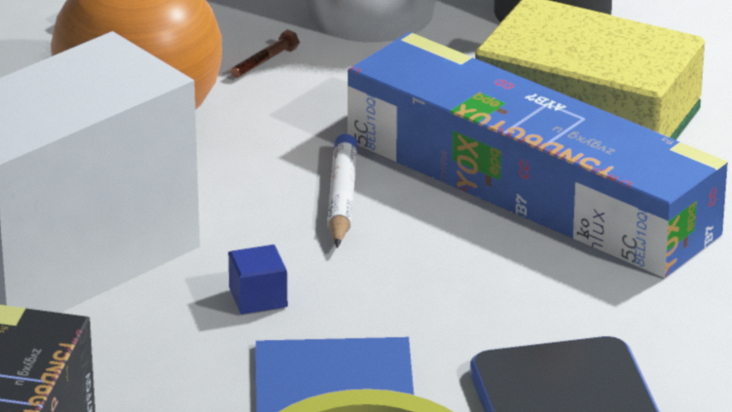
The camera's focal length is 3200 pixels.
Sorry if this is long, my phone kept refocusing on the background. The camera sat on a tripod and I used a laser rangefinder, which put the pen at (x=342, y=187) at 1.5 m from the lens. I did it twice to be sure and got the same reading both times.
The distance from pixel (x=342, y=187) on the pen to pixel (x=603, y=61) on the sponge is 0.14 m.
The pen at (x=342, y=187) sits 1.5 m from the camera.
